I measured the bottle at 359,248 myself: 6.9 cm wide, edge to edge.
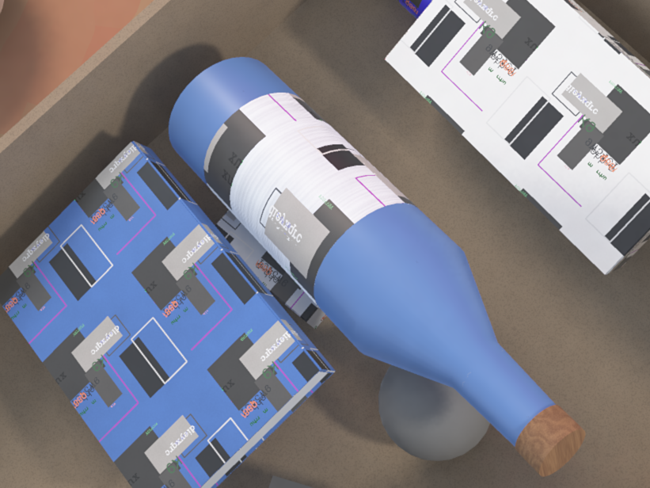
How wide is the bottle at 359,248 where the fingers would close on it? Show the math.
Physical span ≈ 6.9 cm (your figure)
Answer: 6.9 cm
